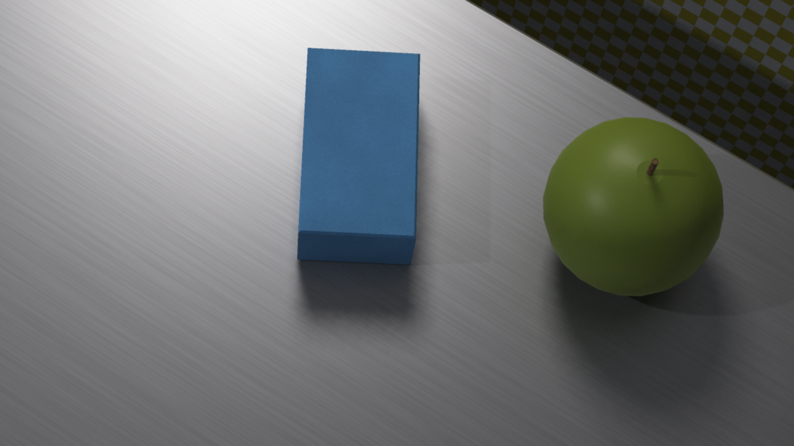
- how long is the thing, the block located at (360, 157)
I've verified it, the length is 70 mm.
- 70 mm, as you mentioned.
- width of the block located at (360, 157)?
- 37 mm
